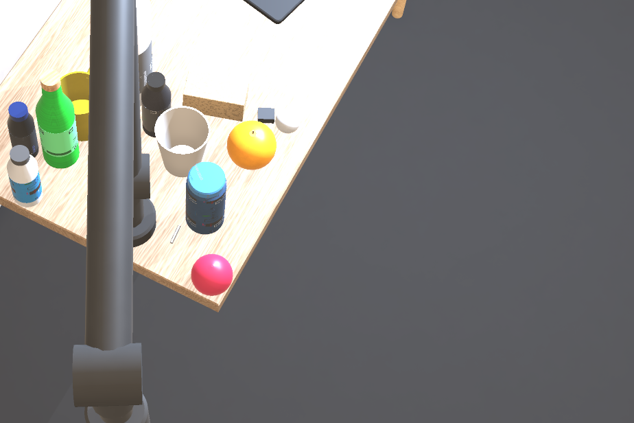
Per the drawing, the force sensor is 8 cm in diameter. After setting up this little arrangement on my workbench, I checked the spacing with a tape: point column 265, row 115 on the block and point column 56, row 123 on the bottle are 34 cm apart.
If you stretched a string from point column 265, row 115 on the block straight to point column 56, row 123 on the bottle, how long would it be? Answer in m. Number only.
0.34
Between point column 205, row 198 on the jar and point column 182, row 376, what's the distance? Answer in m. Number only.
0.85
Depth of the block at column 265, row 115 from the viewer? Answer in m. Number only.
2.07
